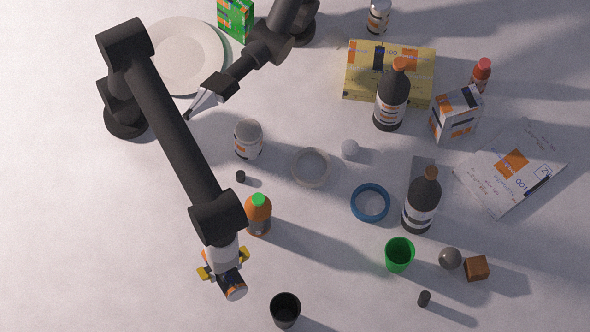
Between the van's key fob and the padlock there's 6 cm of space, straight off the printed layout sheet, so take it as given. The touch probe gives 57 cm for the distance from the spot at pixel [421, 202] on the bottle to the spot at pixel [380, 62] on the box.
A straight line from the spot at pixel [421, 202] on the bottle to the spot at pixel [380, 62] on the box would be 57 cm long.
